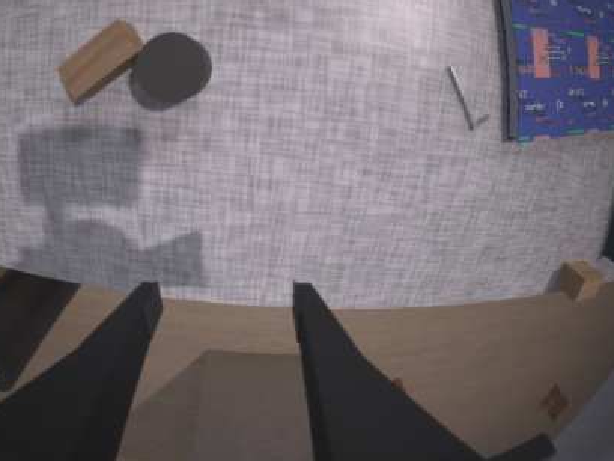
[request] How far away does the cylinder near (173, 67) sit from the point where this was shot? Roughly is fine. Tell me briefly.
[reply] Roughly 12cm.
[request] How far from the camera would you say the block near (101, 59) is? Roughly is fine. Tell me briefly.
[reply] 11cm, roughly.
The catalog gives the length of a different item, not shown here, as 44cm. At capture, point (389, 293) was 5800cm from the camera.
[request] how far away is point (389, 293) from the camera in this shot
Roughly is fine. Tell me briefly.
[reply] Roughly 22cm. The 5800cm figure must have the wrong number or unit.
